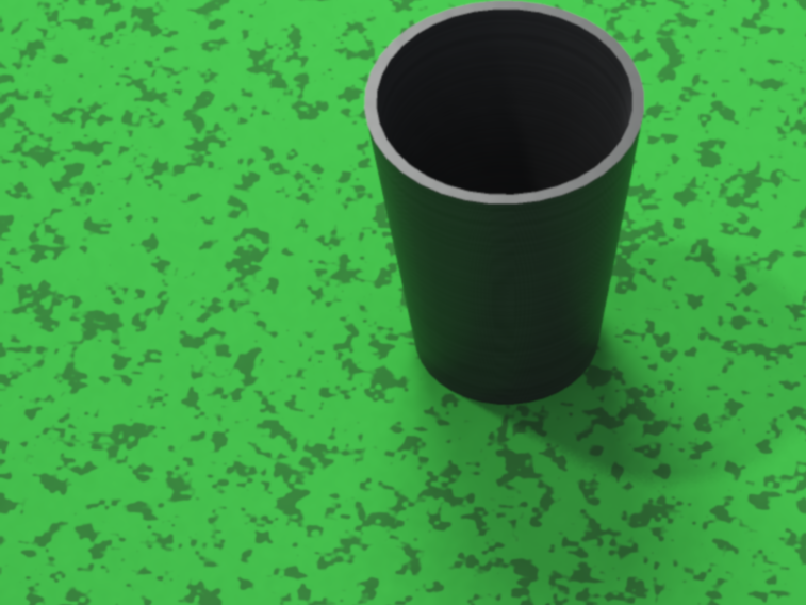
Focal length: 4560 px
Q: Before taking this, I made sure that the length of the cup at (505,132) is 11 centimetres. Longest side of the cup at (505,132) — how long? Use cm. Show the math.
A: True size ≈ 11.0 cm (from the question)
No estimate is needed, so the answer is 11.0 cm.
